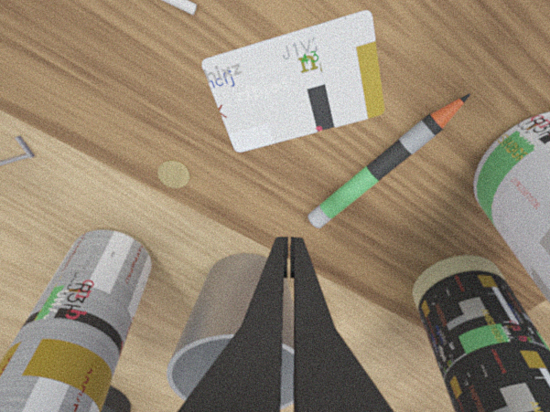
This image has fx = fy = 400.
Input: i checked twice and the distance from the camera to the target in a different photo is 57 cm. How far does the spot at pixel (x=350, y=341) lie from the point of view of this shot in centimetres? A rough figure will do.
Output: about 34 cm
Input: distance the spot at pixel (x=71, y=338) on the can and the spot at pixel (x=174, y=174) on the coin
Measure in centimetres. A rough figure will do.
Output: about 10 cm
